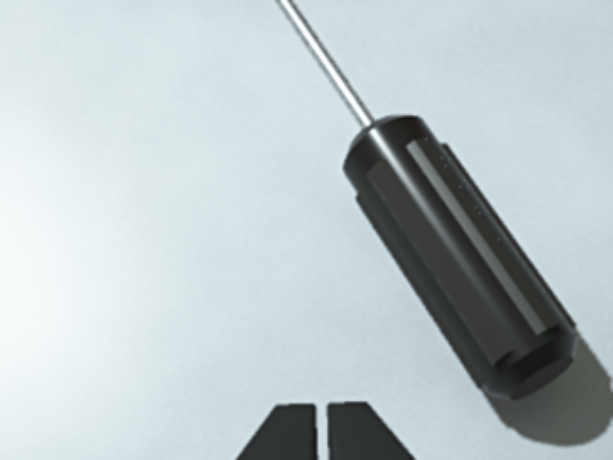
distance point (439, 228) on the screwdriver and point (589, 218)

4 cm

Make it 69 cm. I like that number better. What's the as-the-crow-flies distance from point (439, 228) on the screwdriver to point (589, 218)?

4 cm

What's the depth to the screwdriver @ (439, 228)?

22.1 cm

